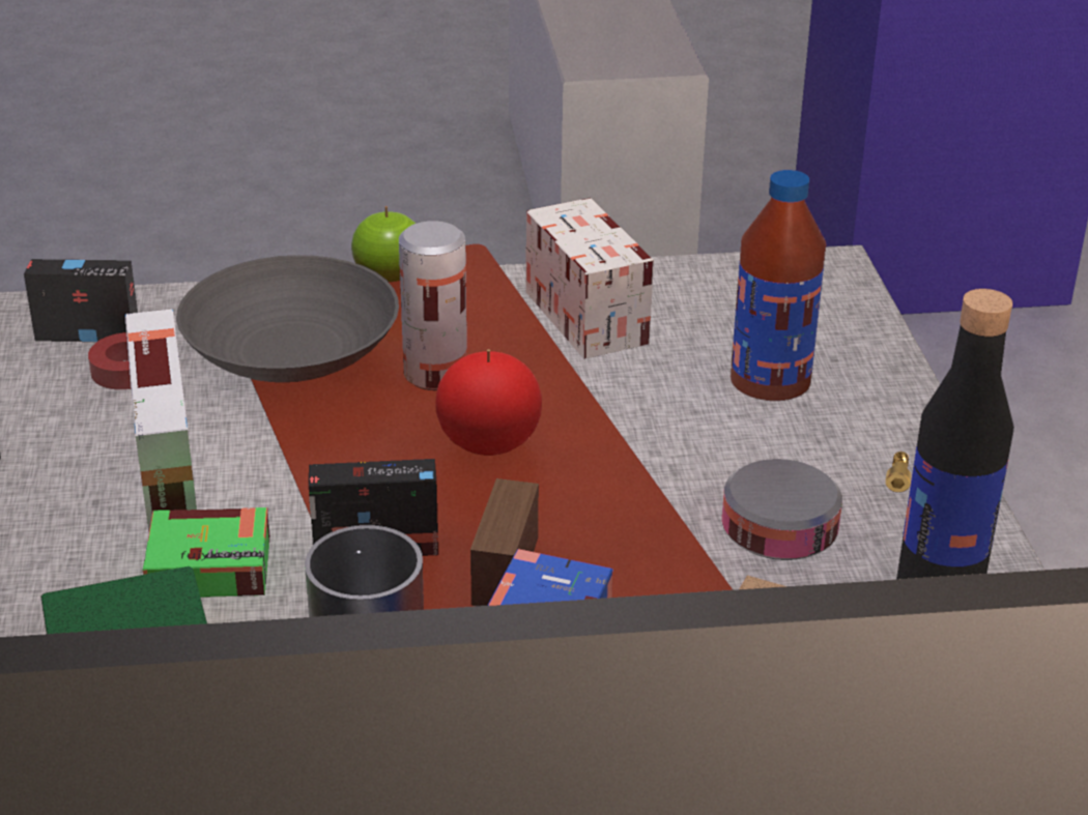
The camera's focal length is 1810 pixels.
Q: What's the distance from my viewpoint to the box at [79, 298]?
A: 60.9in
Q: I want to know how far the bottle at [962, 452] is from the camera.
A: 46.3in
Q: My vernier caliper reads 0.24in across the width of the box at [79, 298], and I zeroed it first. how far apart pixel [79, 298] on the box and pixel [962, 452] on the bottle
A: 29.8in
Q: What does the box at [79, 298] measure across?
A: Roughly 3.7in. The 0.24in figure must have the wrong number or unit.
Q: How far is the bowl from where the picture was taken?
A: 62.5in
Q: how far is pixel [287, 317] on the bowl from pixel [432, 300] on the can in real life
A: 7.7in
